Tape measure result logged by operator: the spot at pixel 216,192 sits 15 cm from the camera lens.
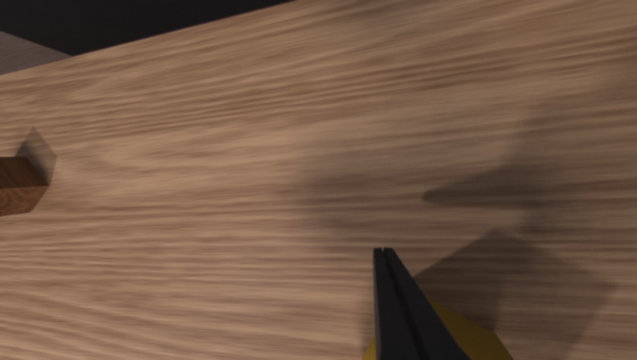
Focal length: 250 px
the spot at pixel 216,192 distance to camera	15 cm
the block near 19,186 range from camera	17 cm
